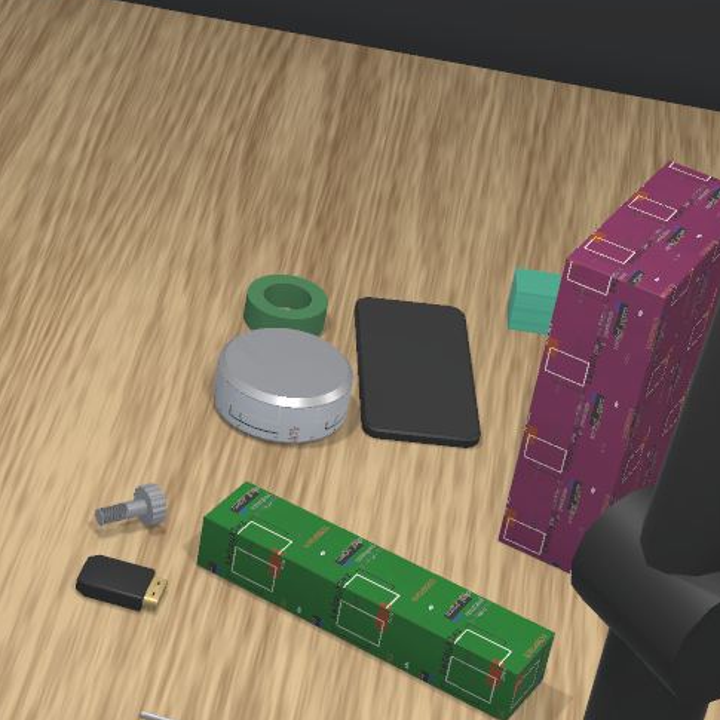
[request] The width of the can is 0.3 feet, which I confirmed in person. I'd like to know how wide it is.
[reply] 0.3 feet
